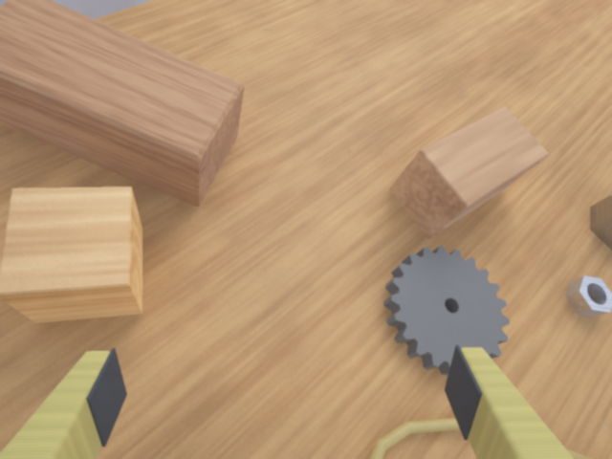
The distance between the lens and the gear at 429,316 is 164mm.
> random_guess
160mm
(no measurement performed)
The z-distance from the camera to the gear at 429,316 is 164mm.
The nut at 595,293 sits 195mm from the camera.
